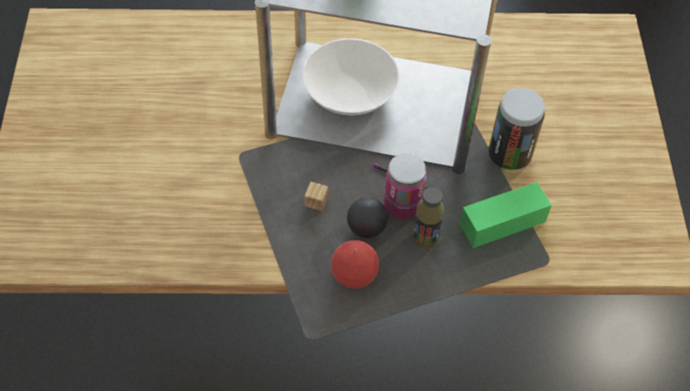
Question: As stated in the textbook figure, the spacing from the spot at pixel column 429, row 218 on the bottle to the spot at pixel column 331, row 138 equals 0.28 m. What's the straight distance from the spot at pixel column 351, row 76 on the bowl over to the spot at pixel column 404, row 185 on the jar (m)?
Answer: 0.33 m

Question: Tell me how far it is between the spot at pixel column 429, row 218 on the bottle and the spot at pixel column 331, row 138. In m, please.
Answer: Using the given value, 0.28 m.

